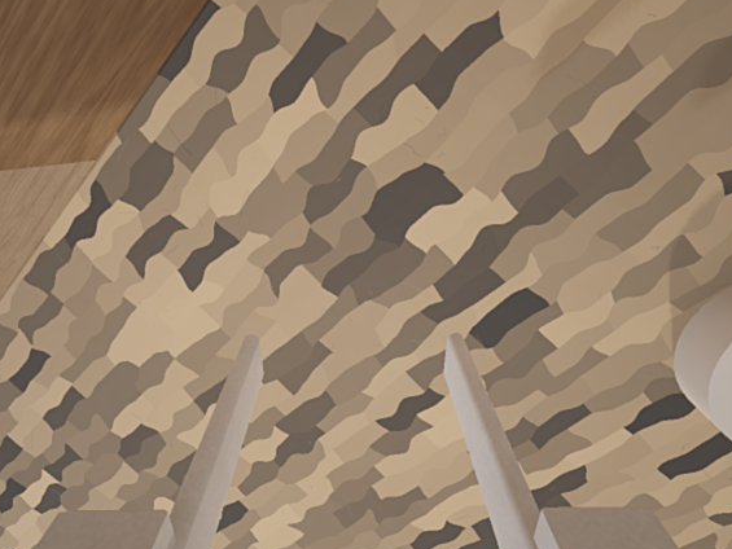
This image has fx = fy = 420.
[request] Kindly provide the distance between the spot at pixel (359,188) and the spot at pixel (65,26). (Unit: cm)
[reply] 55.3 cm.
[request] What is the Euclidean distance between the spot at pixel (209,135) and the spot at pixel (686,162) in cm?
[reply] 15.6 cm.
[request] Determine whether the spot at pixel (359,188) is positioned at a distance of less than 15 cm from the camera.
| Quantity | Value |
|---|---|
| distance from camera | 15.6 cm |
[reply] No.
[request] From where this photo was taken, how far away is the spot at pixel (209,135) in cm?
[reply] 15.5 cm.
